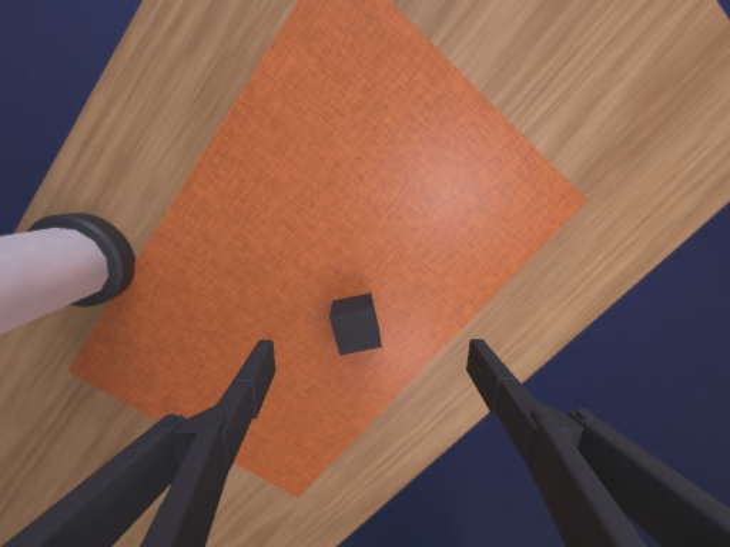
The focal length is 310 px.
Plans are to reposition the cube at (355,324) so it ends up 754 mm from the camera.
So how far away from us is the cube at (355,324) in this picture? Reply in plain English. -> The cube at (355,324) sits about 289 mm away.
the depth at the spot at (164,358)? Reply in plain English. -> The camera is 342 mm from the spot at (164,358).
